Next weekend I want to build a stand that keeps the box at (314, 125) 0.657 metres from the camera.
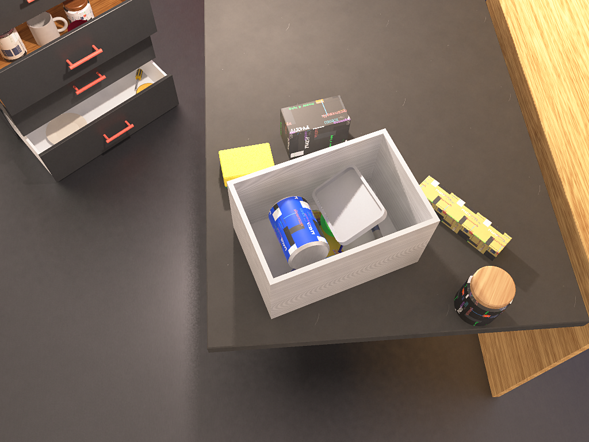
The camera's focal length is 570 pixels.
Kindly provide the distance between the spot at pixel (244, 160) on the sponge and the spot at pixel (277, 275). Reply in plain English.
I'd say 0.242 metres.
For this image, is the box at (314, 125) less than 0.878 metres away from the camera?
No.
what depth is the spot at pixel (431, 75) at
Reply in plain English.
The camera is 1.301 metres from the spot at pixel (431, 75).
